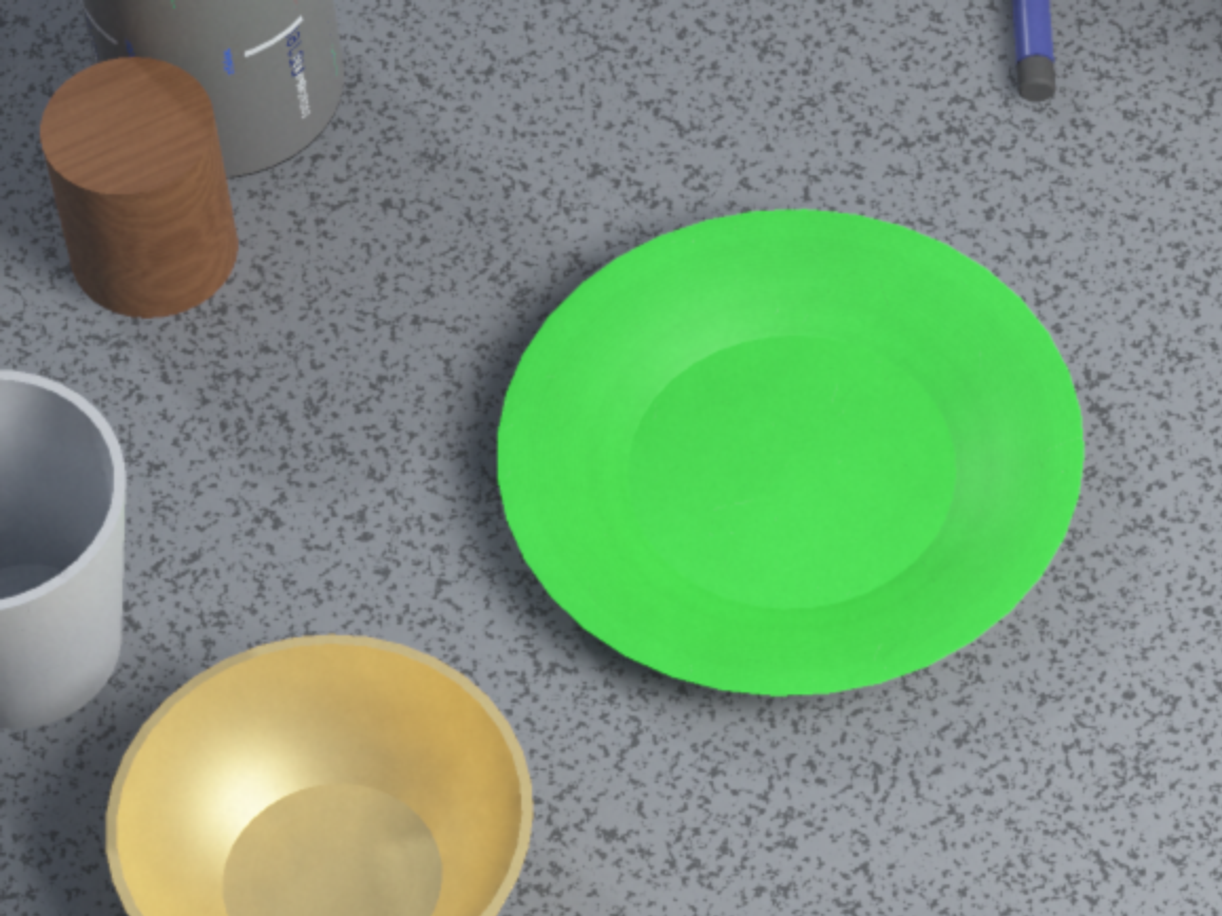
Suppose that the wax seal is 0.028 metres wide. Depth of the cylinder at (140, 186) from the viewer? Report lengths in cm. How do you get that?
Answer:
Actual size ≈ 4.9 cm
Endpoints: (58, 204), (223, 171)
Apparent size = √((223 − 58)² + (204 − 171)²) = 168 px
Focal length ≈ 4940 px
Depth = focal length × actual size ÷ apparent size = 4940 × 4.9 ÷ 168 = 144.1 cm
